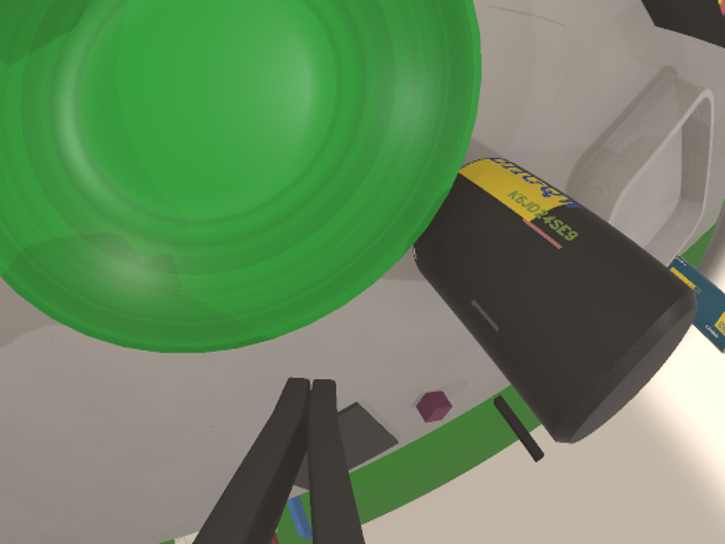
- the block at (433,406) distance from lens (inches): 10.1
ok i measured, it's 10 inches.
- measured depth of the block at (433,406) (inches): 10
